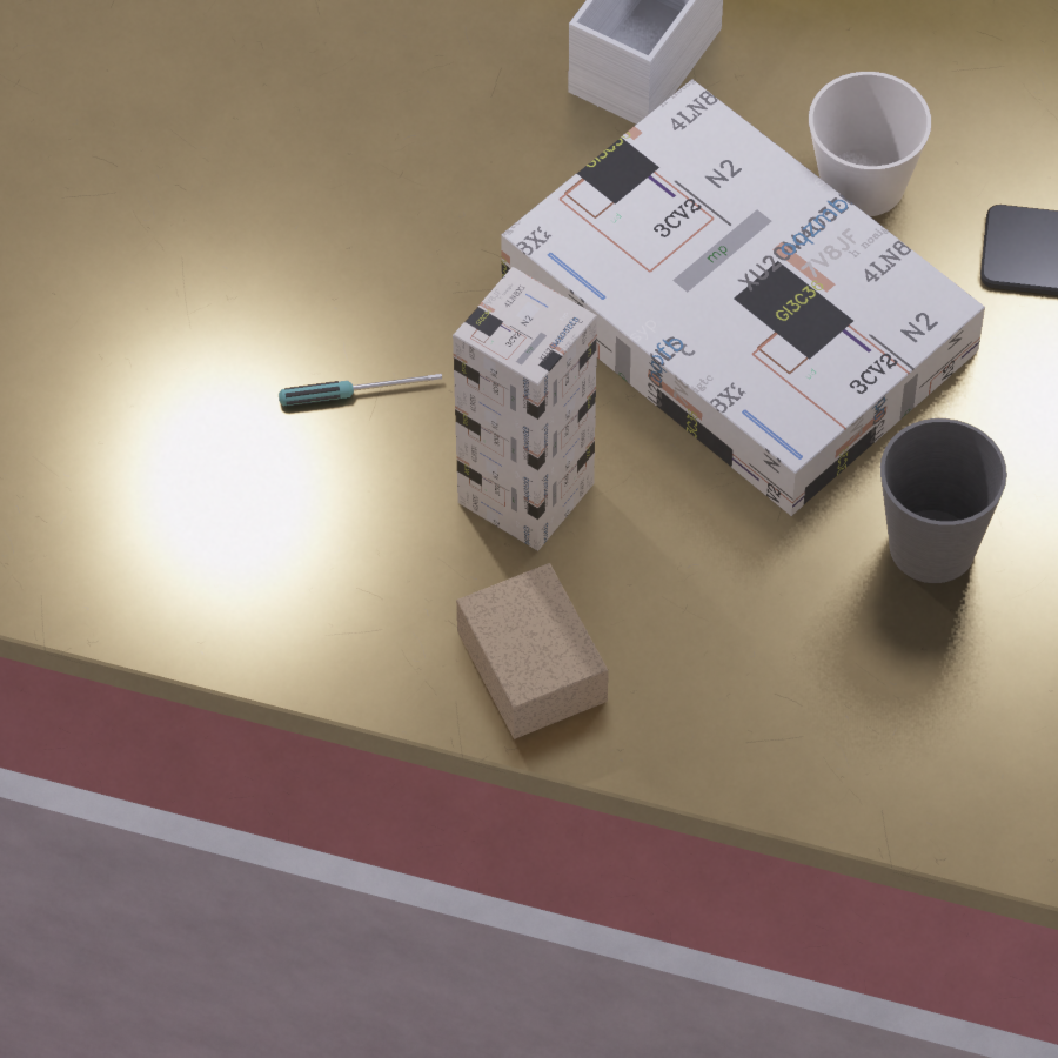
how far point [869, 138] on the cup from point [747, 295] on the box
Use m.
0.2 meters

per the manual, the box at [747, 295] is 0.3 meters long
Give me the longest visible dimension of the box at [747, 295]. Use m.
0.3 meters

